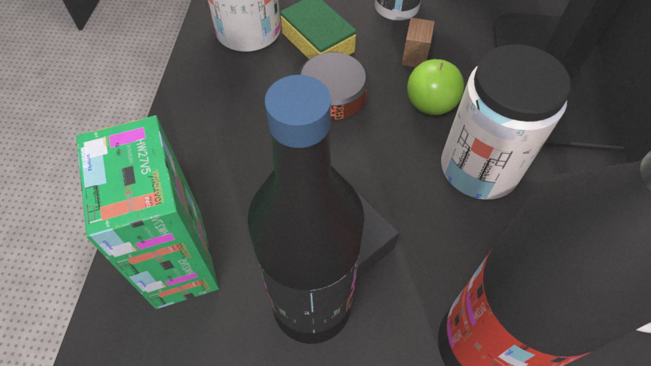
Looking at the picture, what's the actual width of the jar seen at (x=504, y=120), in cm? 8.7 cm, roughly.
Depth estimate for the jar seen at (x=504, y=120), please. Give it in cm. Estimated at 43.3 cm.
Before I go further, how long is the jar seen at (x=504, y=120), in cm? Approximately 16.2 cm.
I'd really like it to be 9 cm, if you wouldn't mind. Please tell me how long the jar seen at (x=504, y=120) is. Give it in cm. 16.2 cm.
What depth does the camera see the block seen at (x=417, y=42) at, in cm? Maybe 61 cm.
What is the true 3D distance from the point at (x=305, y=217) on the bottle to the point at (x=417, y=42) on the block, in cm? ~40.2 cm
